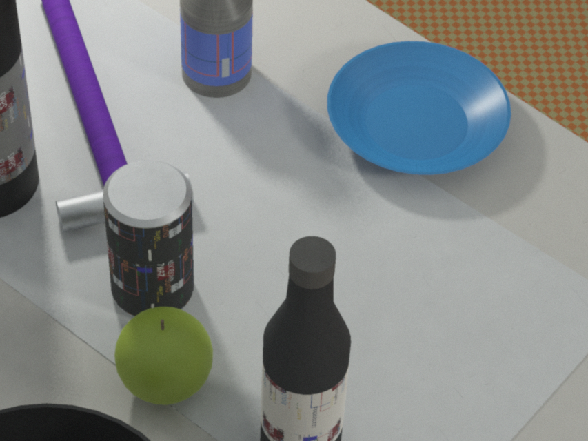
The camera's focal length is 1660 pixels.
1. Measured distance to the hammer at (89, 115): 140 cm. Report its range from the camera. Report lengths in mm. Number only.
1400
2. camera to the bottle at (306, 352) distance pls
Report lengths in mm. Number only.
1092
